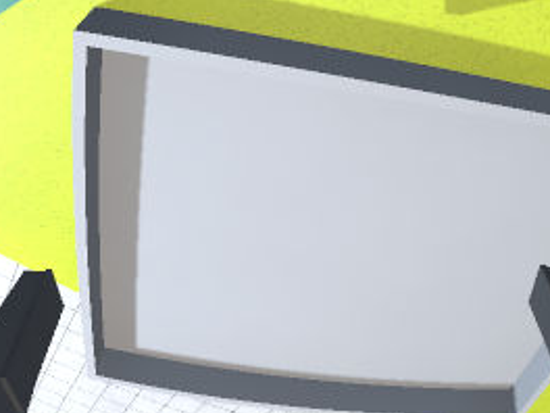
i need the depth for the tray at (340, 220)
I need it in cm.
about 21.7 cm
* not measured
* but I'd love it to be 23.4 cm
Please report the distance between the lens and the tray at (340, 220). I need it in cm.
about 21.7 cm
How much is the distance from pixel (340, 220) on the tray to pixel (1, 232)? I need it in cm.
about 14.1 cm
